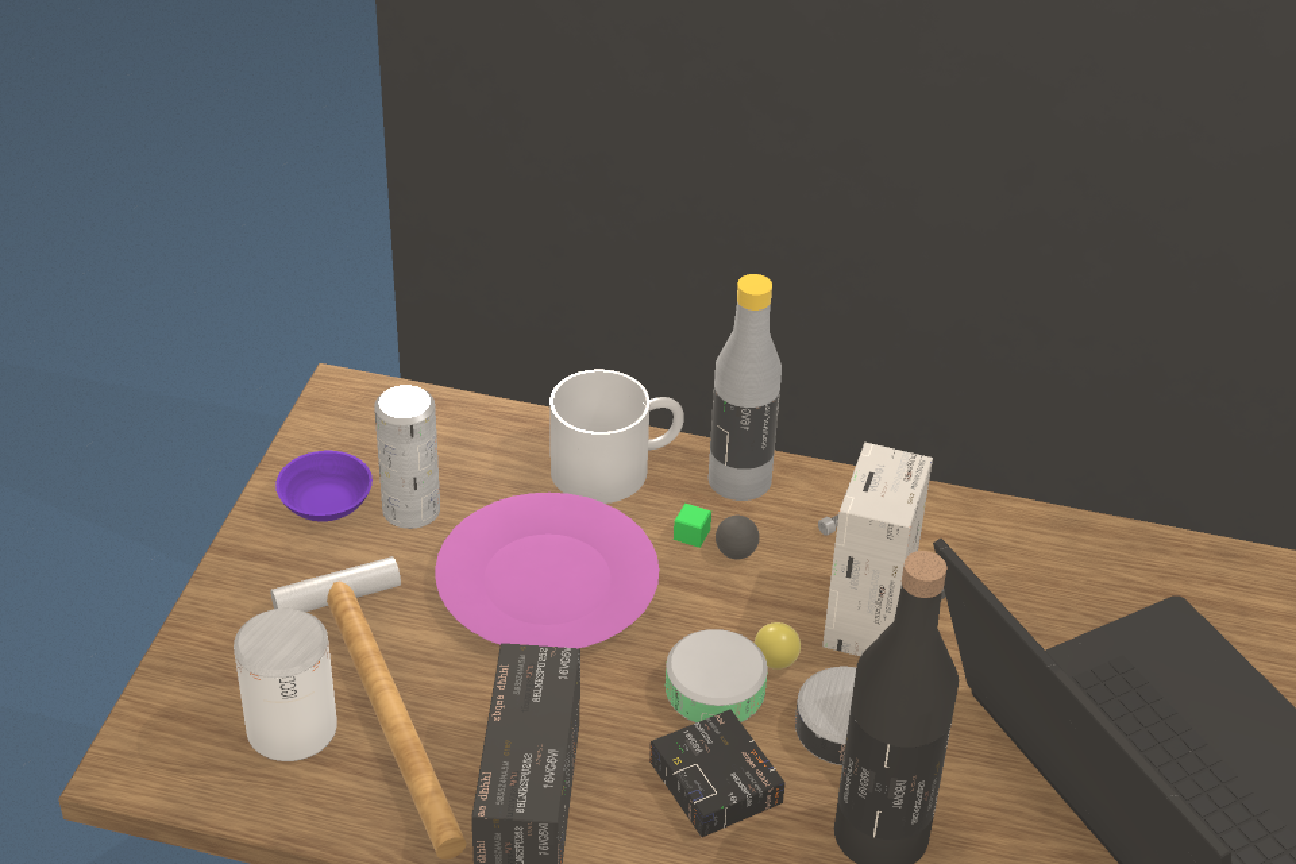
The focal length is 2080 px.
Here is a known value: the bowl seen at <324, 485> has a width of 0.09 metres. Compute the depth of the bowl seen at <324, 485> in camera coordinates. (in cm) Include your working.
Physical size ≈ 9.0 cm (your figure)
Edge pixels: (276, 486), (370, 486)
Size in pixels = 370 - 276 = 94 px
Distance = focal length × physical size / size in pixels = 2080 × 9.0 / 94 = 199.1 cm
